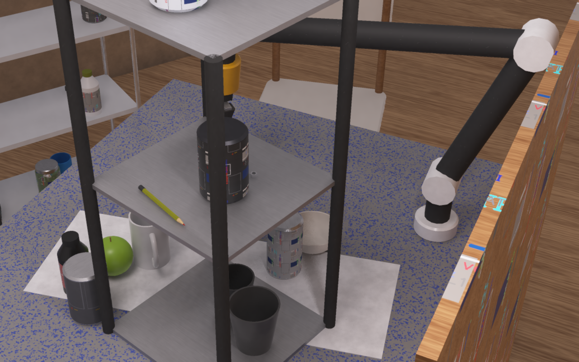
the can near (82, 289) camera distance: 56.8 in.
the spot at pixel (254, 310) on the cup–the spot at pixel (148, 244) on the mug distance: 9.9 in.
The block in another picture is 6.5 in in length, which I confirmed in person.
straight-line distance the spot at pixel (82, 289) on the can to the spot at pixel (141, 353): 5.8 in.
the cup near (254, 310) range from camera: 57.7 in.
